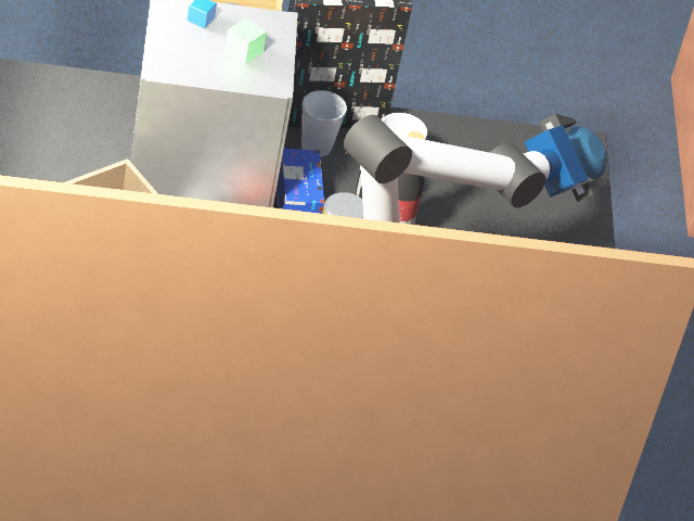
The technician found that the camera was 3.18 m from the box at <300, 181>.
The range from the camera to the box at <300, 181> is 3.18 m.
